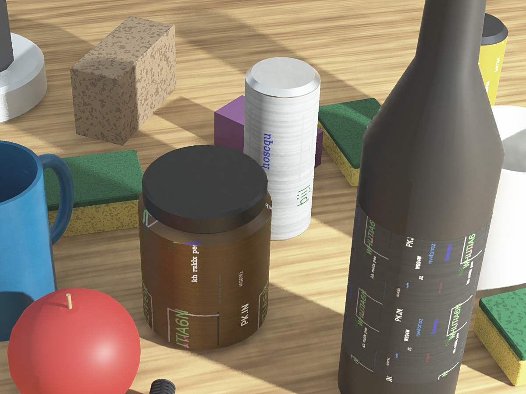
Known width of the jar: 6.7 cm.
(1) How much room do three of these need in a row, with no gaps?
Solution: 20.1 cm.
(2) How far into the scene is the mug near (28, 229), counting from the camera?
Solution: ~51 cm.
